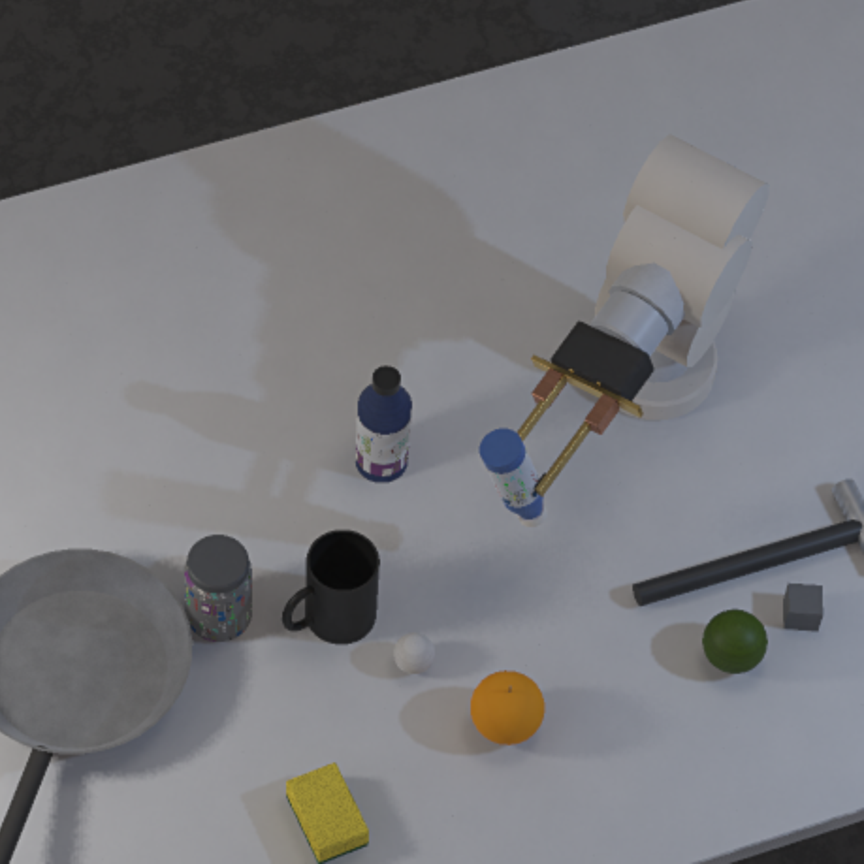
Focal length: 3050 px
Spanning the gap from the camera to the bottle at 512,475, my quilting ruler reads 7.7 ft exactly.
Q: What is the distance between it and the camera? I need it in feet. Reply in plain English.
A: The depth is 7.7 ft.
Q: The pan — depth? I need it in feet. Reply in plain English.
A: It's 8 ft away.
